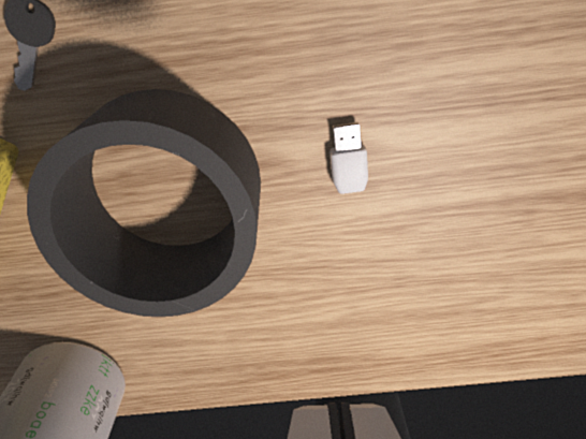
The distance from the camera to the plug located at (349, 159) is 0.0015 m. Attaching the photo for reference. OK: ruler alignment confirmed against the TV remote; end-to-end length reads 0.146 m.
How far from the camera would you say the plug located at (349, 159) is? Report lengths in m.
I think there's been a mix-up: it looks like 0.216 m, not 0.0015 m.
